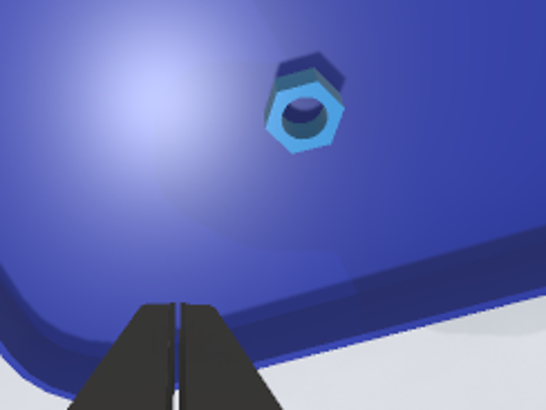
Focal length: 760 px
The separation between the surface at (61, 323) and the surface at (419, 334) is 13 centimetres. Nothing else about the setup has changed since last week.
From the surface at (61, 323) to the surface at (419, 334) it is 13 centimetres.
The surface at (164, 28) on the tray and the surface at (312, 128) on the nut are 5.1 centimetres apart.
